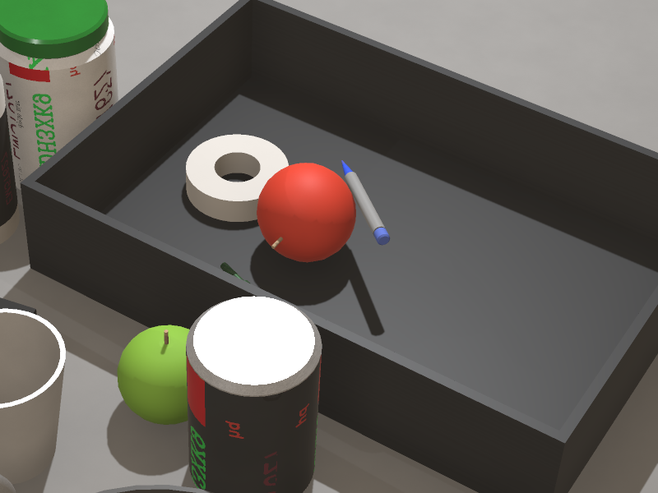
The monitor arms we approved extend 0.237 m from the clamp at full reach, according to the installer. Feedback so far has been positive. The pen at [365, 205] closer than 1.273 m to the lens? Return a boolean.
True
